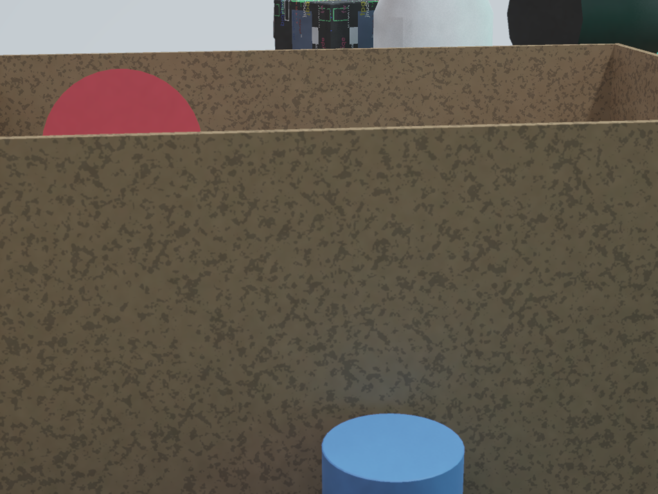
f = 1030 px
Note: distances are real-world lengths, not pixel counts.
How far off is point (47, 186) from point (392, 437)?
149 mm

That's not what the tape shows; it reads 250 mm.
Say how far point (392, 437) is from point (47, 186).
250 mm

